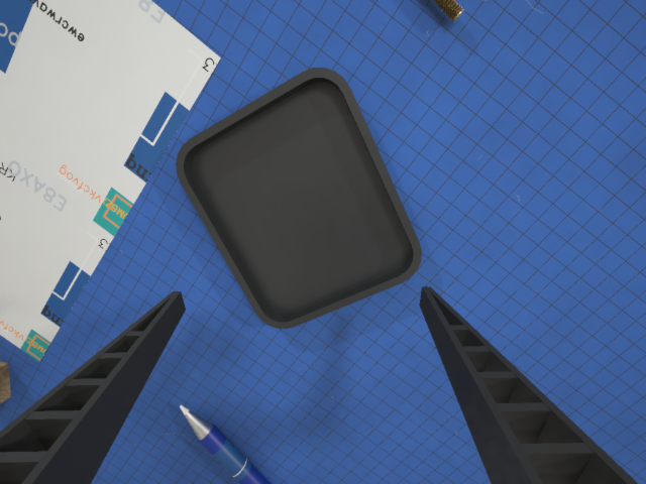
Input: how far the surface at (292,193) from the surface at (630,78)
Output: Estimated: 20.5 centimetres.
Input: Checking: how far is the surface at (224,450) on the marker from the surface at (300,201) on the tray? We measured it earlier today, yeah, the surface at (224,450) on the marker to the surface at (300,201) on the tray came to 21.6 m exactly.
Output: About 21.6 centimetres, going by the photo. Is 21.6 m a typo?
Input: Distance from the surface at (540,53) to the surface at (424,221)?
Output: I'd say 11.3 centimetres.
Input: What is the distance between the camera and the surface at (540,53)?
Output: Roughly 17.7 centimetres.
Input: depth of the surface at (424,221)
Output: 20.7 centimetres from the camera.
